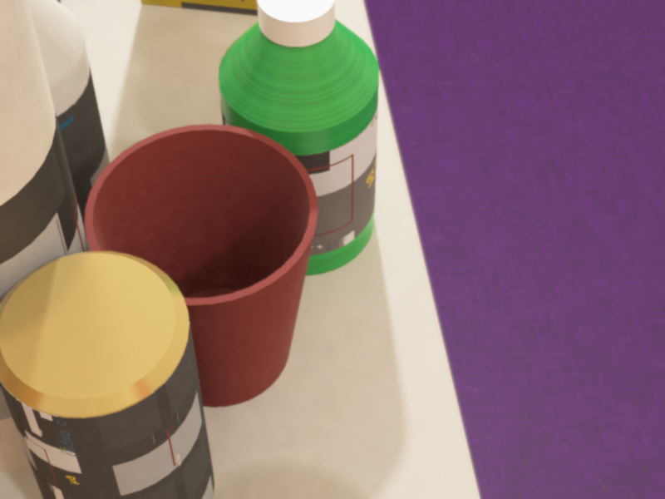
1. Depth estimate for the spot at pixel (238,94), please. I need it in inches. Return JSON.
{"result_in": 20.9}
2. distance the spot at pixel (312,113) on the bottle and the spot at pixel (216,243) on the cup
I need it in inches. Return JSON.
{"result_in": 3.2}
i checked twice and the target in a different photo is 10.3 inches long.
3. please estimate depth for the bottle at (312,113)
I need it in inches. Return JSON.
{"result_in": 20.6}
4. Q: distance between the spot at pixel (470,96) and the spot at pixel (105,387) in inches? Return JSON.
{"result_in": 53.8}
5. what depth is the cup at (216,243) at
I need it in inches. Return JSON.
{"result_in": 22.6}
